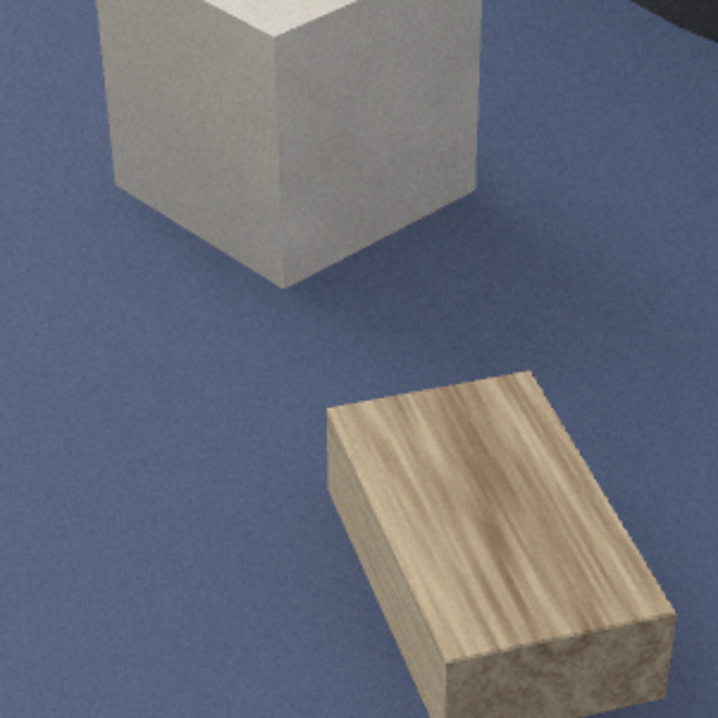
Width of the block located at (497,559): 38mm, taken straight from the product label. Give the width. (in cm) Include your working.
True size = 3.8 cm (from the question)
So the width is 3.8 cm.
